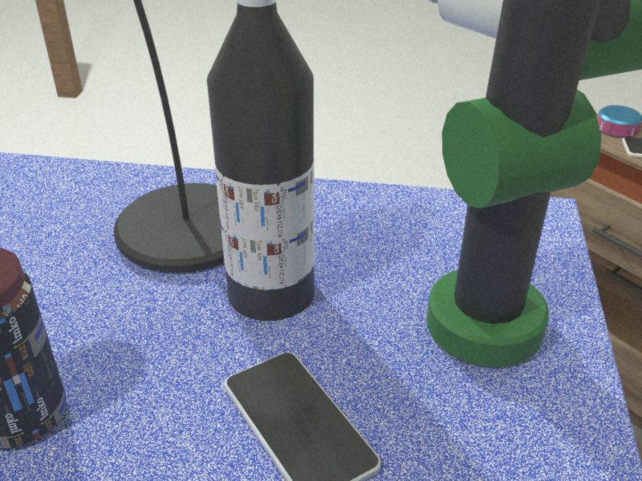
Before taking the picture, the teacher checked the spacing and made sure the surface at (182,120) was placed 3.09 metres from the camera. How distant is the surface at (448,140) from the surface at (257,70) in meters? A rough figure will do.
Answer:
0.16 metres
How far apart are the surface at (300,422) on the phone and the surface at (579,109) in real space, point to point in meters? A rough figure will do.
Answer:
0.33 metres
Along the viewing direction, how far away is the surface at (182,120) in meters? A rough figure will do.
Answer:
3.09 metres
